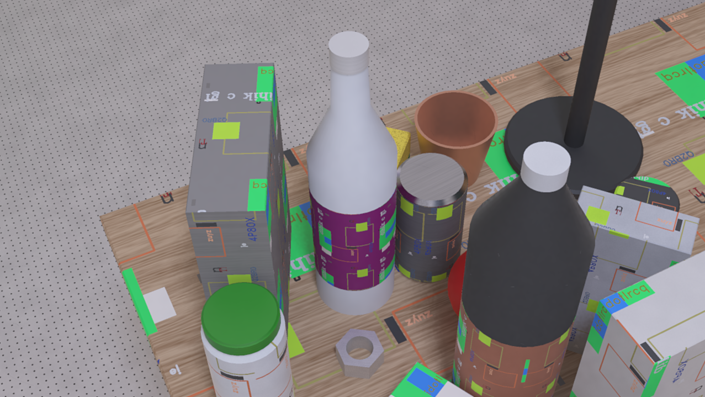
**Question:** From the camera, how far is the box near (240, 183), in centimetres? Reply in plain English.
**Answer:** The distance from the camera to the box near (240, 183) is 71.9 cm.

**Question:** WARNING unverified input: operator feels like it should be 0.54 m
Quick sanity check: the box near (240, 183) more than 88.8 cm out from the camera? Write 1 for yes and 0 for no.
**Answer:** 0

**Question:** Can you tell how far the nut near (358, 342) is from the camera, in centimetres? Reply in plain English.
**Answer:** The depth of the nut near (358, 342) is 87.4 cm.

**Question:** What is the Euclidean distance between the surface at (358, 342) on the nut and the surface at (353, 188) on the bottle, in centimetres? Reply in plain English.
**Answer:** Going straight from the surface at (358, 342) on the nut to the surface at (353, 188) on the bottle covers 17.6 cm.

